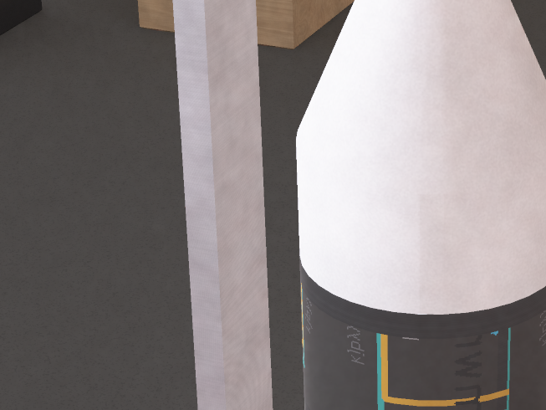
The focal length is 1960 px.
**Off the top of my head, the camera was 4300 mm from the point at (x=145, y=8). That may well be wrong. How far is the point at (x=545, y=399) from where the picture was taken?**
About 557 mm.

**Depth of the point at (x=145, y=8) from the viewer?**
About 3612 mm.

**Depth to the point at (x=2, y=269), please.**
About 2779 mm.

